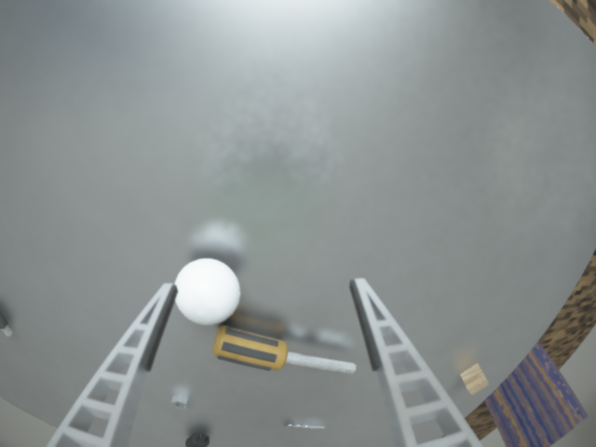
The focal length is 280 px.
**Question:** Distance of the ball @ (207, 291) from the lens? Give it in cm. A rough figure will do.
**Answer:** I'd estimate 15 centimetres.

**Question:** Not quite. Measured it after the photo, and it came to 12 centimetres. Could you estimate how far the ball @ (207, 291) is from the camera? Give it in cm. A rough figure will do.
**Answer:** Using the given value, 12 centimetres.

